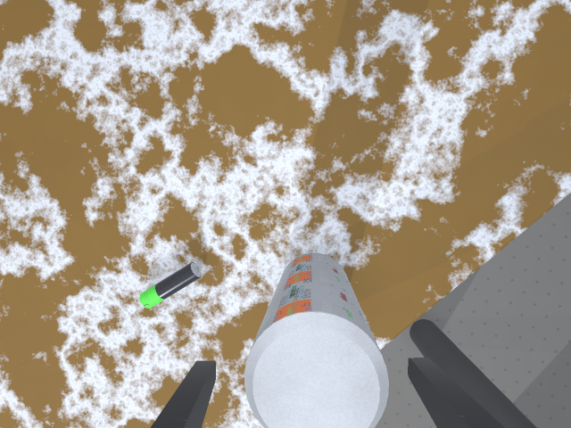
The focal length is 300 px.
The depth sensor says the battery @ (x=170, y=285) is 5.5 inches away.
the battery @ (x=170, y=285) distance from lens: 5.5 inches.
